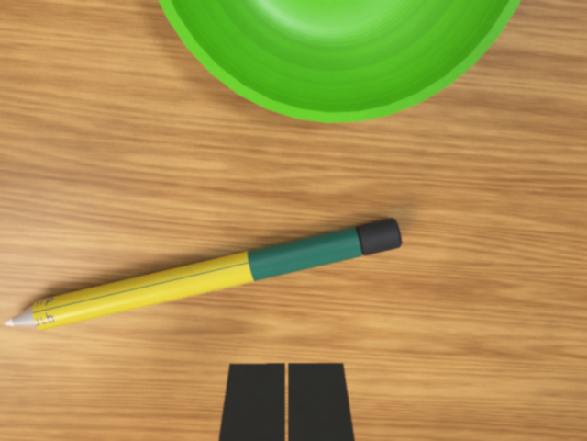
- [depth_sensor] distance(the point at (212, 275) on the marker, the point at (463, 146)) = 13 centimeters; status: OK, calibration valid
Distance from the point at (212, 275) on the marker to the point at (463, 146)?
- 13 centimeters
